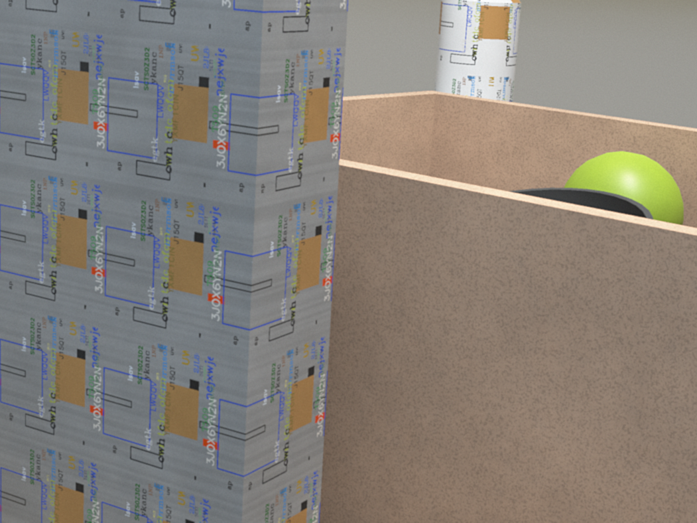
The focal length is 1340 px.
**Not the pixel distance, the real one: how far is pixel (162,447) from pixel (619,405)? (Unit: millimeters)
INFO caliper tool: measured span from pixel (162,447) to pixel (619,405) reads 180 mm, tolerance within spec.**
180 mm

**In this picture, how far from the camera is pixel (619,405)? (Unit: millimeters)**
521 mm

